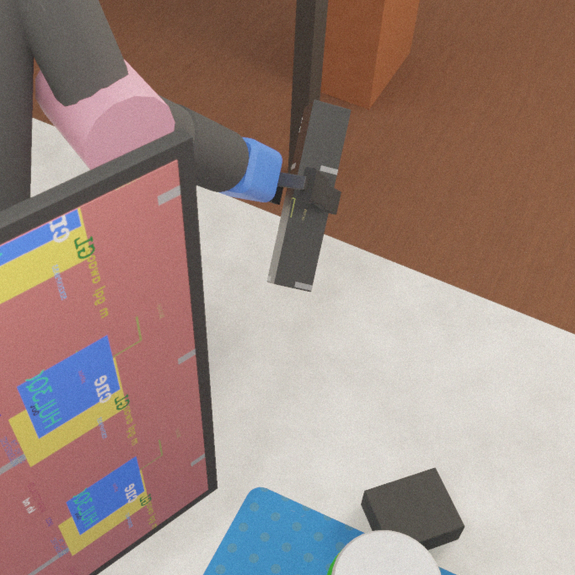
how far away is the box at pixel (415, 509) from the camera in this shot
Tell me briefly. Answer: Approximately 728 mm.
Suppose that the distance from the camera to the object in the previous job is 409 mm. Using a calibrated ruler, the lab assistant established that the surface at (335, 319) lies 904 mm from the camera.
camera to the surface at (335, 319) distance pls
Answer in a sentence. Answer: The stated value is 904 mm.
